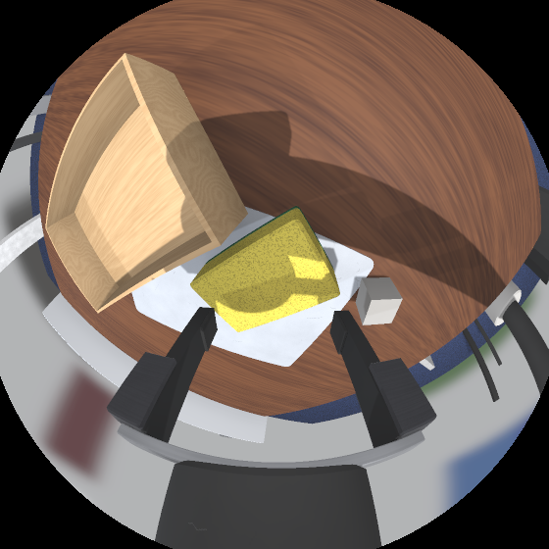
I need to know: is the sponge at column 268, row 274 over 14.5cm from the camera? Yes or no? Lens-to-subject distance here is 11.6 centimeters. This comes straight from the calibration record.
no
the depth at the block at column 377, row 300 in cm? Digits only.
12.7
